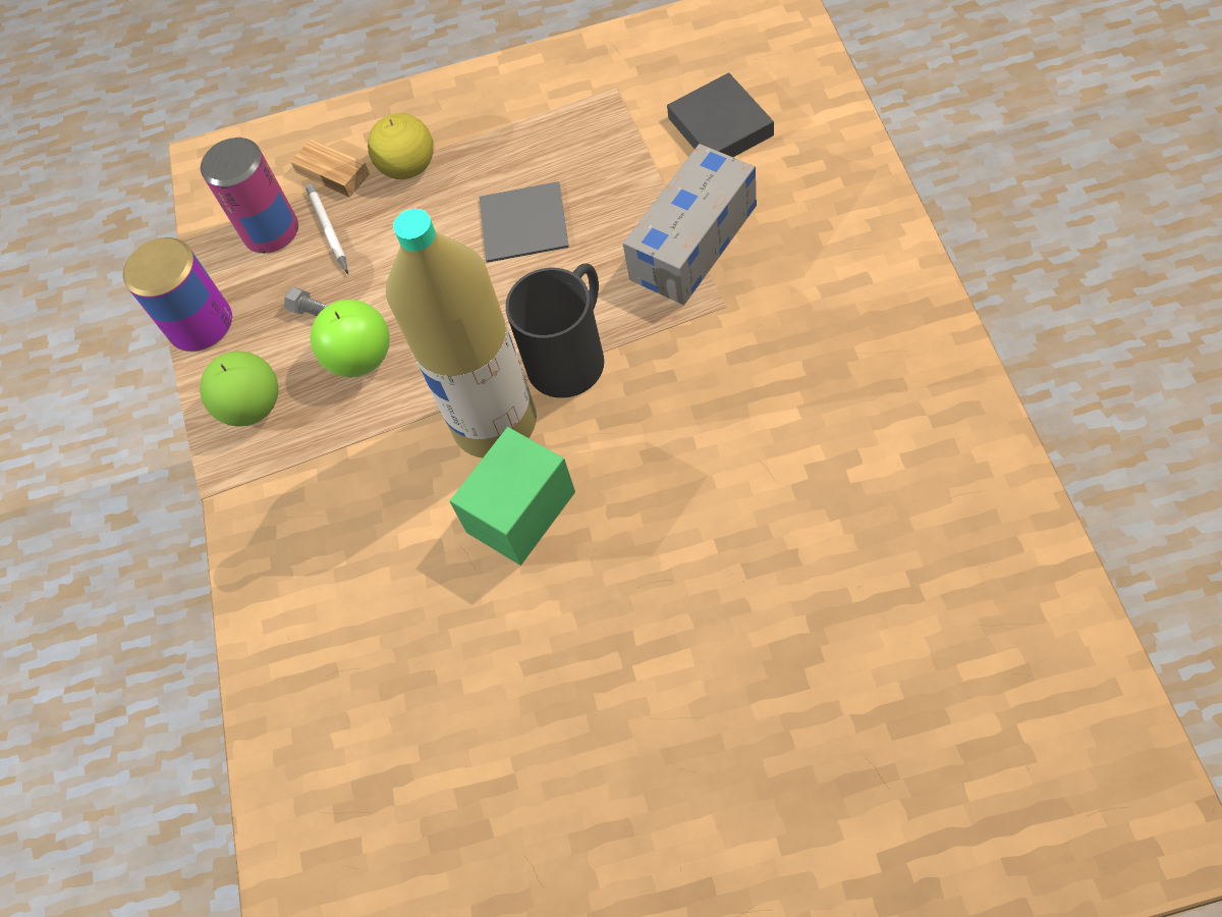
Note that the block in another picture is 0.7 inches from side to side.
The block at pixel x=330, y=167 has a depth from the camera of 54.8 inches.
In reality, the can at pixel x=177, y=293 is 2.8 inches wide.
